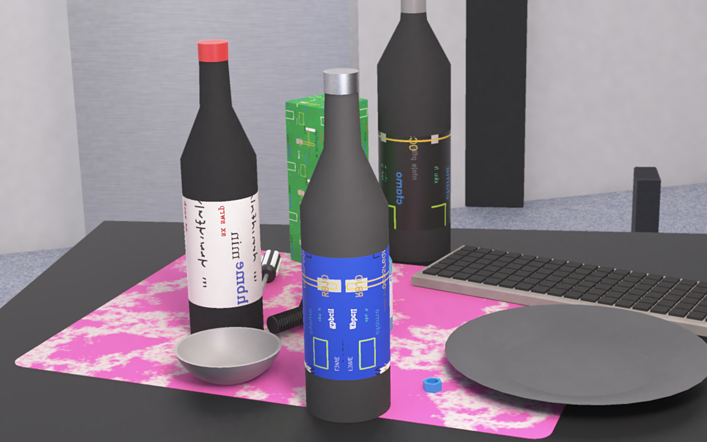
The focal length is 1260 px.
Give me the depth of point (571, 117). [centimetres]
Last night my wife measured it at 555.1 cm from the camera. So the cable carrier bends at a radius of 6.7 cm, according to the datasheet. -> That's 555.1 cm.
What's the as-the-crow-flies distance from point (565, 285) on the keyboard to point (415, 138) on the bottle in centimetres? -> Straight line: 30.6 cm.
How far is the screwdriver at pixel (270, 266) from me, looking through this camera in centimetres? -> 175.8 cm.
